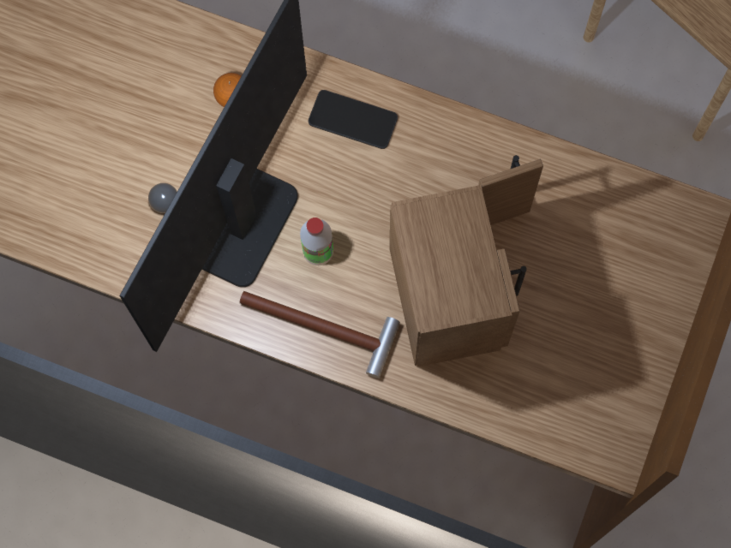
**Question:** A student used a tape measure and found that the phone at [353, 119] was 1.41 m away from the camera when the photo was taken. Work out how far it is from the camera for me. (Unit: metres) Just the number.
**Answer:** 1.41

